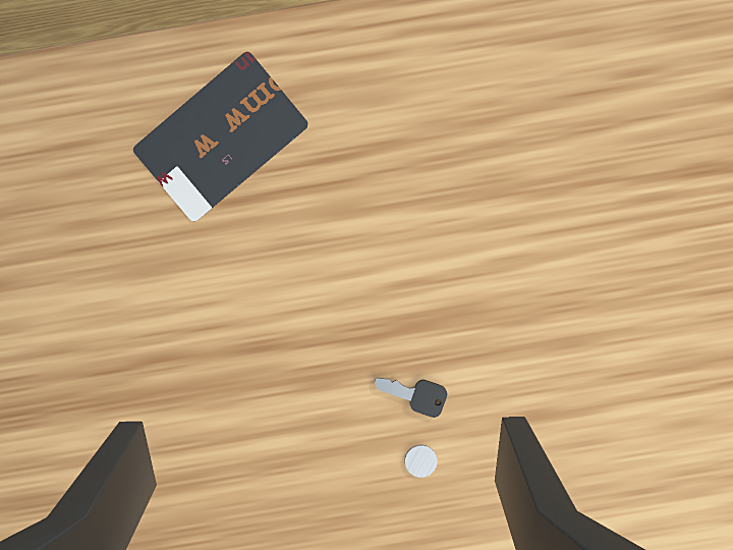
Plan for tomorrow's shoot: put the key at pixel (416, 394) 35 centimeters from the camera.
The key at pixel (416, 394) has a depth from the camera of 29.4 centimeters.
